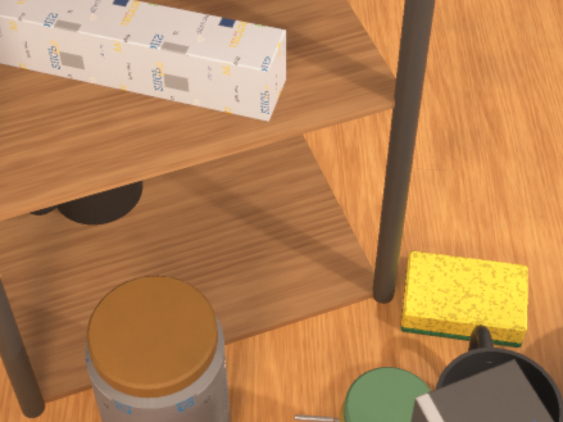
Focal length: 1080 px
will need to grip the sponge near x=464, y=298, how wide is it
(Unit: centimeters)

6.3 centimeters.

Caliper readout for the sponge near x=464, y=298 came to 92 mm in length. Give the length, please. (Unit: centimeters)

9.2 centimeters.

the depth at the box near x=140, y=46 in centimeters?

65.9 centimeters.

